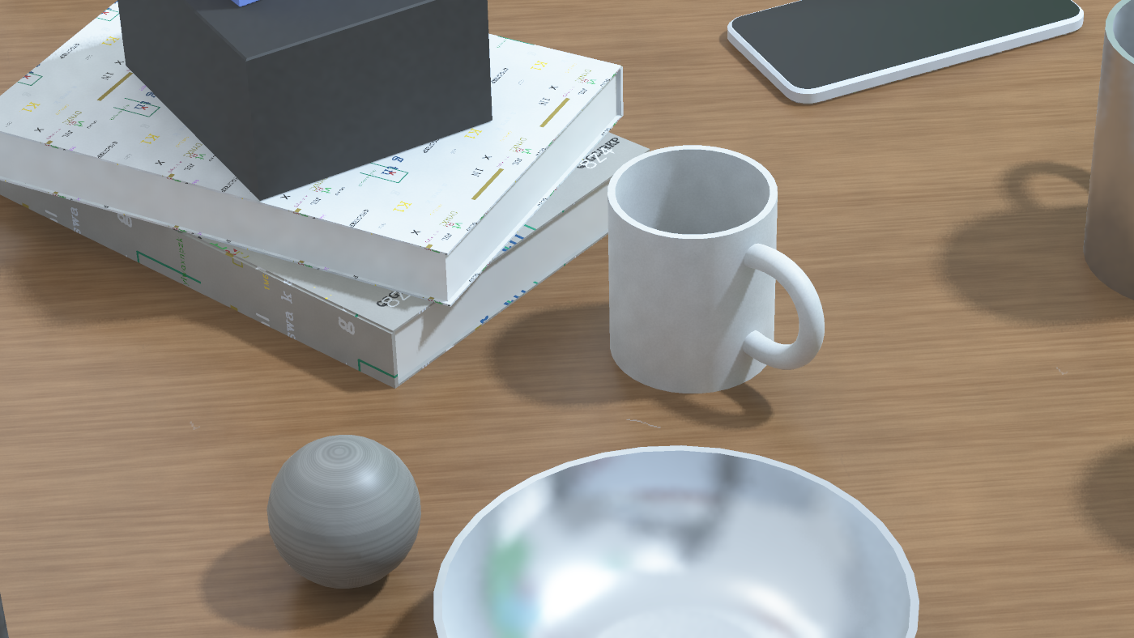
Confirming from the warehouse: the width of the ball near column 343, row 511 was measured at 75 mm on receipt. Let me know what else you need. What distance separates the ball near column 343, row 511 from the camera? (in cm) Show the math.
Real size = 7.5 cm, as given
Endpoints: (278, 474), (410, 548)
Size in pixels = √((410 - 278)² + (548 - 474)²) = 151 px
Focal length ≈ 2950 px
Depth = focal length × real size / size in pixels = 2950 × 7.5 / 151 = 146.5 cm
